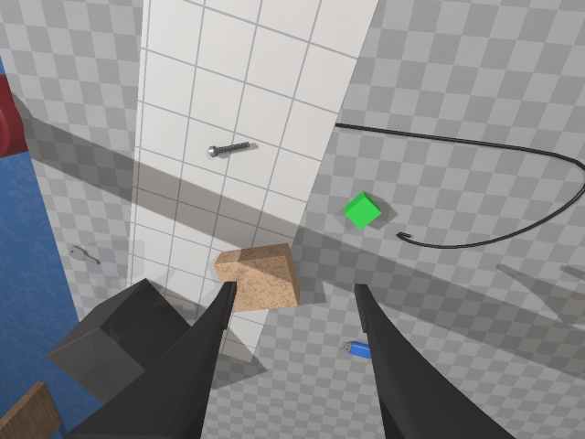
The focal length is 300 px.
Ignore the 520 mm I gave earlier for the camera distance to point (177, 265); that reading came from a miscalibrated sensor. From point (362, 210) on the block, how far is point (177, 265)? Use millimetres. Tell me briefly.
A string stretched from point (362, 210) on the block to point (177, 265) would measure 252 mm.
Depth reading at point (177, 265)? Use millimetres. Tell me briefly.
In camera coordinates, point (177, 265) has a depth of 398 mm.
